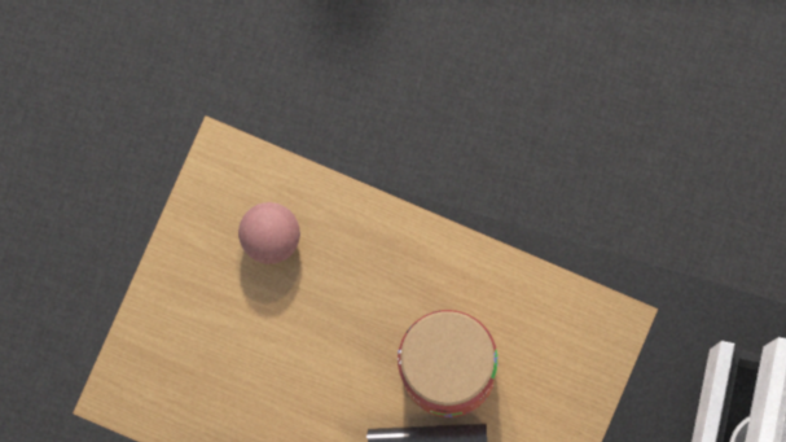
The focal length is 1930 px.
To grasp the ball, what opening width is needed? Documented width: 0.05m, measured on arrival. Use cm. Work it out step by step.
Physical size = 5.0 cm (given)
No estimate is needed, so the answer is 5.0 cm.
